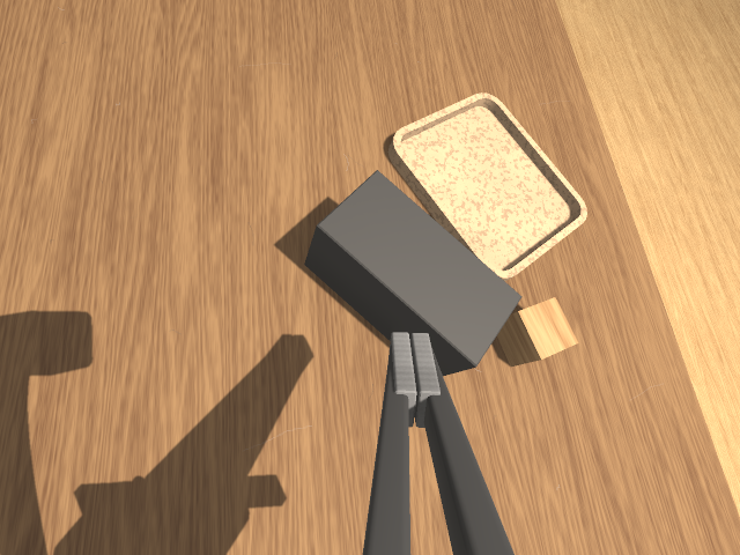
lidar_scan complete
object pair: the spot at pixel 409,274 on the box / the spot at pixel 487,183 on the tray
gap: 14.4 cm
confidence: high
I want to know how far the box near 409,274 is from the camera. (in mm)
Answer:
Roughly 204 millimetres.
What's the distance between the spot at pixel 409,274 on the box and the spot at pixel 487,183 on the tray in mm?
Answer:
144 millimetres.
